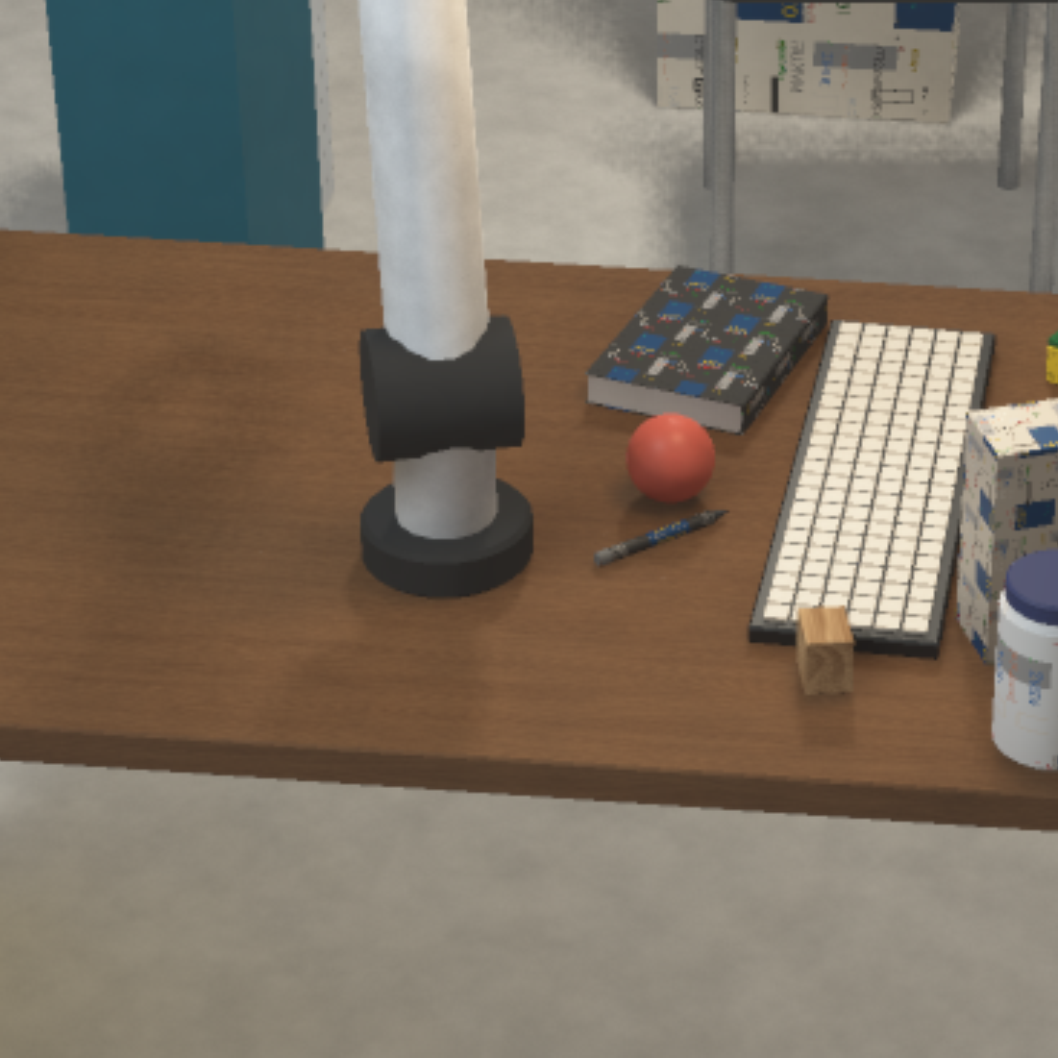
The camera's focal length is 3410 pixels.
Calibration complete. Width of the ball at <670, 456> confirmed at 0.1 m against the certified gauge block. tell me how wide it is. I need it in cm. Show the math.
Physical span = 10.0 cm, as given
No estimate is needed, so the answer is 10.0 cm.
